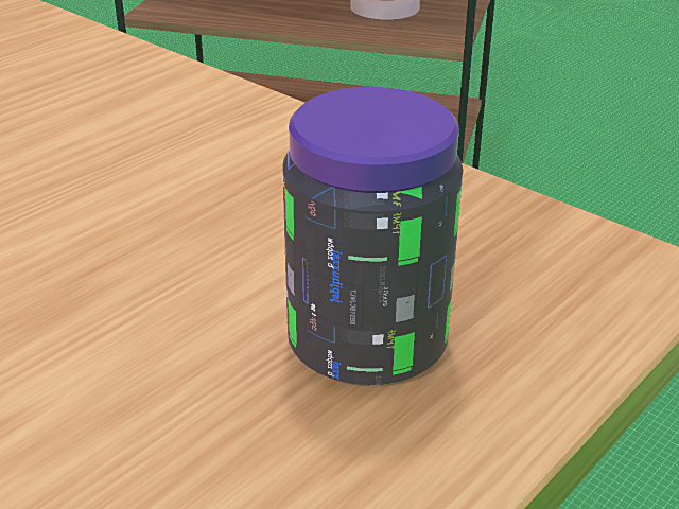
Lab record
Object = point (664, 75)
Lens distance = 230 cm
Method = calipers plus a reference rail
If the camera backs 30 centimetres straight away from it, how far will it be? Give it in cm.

260 centimetres

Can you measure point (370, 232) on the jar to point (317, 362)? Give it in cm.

7.3 centimetres

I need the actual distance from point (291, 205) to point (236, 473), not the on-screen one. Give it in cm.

10.7 centimetres

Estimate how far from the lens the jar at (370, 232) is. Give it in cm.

36.4 centimetres

